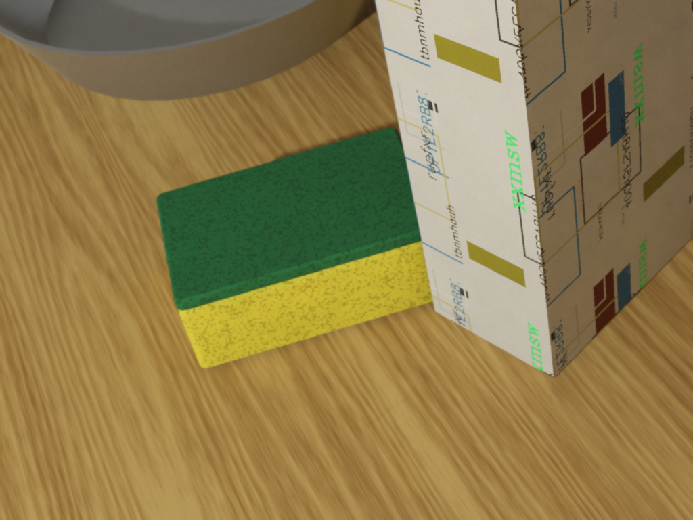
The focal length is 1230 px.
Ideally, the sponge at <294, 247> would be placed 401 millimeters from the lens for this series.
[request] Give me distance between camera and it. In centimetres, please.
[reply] 46.1
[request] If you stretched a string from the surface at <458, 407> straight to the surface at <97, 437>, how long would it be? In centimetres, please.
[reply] 13.6
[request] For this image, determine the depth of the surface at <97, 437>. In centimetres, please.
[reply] 46.5
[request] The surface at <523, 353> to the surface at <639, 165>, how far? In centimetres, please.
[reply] 7.9
